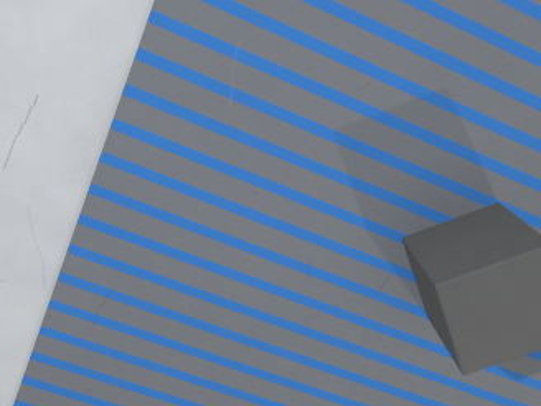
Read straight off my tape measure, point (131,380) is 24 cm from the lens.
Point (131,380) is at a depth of 24 cm.
